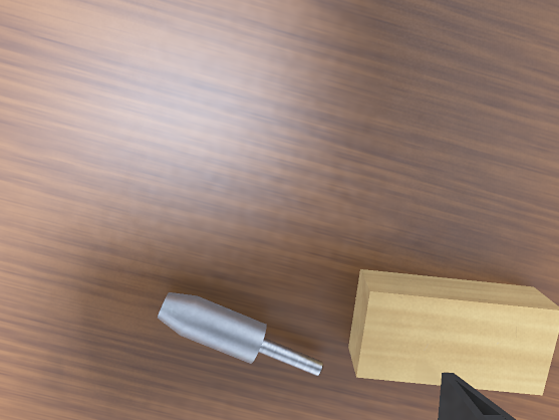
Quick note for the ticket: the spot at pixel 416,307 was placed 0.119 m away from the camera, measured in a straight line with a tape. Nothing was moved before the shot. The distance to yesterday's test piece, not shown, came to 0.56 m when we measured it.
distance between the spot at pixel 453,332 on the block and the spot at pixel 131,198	0.085 m
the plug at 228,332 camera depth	0.126 m
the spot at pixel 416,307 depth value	0.119 m
